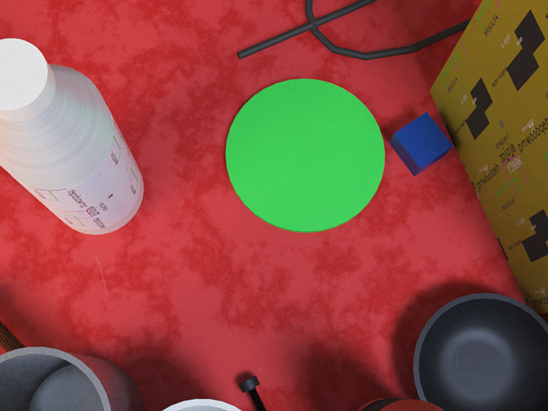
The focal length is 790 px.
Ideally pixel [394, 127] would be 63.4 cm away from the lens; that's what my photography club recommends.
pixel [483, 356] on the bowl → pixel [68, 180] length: 25.9 cm
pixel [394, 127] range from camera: 49.8 cm
